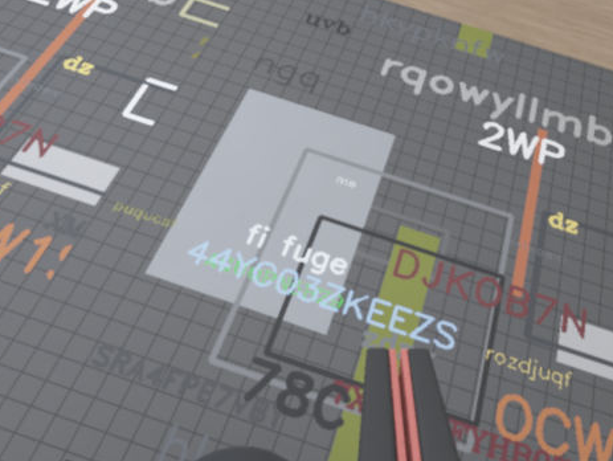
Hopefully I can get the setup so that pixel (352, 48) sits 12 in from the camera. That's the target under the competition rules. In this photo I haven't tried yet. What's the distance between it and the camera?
13.7 in

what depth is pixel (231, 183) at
11.6 in

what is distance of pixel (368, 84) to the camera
13.2 in

